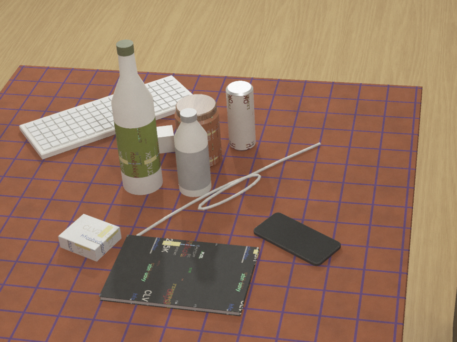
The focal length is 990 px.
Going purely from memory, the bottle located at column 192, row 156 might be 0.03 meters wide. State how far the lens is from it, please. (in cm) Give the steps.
True span ≈ 6.0 cm
Opposite edges: (175, 153), (208, 151)
Span in the image = √((208 - 175)² + (153 - 151)²) = 33 px
Distance = focal length · true span / span in the image = 990 · 6.0 / 33 = 180.0 cm
